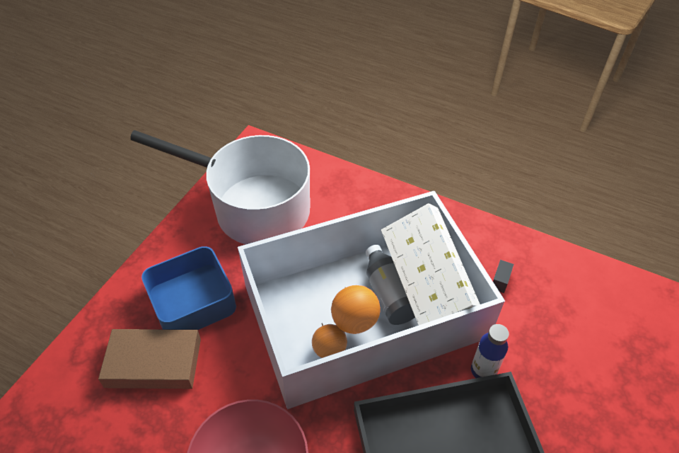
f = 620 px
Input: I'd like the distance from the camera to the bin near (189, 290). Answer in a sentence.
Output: The range from the camera to the bin near (189, 290) is 116.6cm.
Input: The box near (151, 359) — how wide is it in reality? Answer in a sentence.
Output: The span of the box near (151, 359) from edge to edge is 10cm.
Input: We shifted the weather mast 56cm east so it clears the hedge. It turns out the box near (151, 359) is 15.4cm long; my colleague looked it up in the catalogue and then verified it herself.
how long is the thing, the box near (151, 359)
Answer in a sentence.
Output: The true length of the box near (151, 359), not its pixel size, is 15.4cm.
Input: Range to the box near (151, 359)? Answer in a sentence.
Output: Along the camera's viewing axis, the box near (151, 359) is 104cm out.
